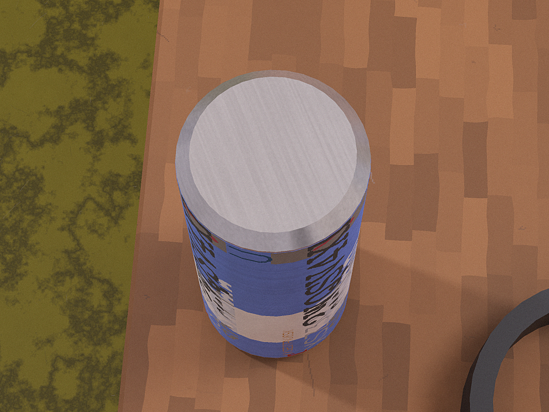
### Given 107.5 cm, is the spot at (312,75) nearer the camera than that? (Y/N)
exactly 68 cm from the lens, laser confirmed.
Y.

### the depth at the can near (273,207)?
About 45.9 cm.

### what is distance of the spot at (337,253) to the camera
About 49.3 cm.

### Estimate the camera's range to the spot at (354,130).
About 47.1 cm.

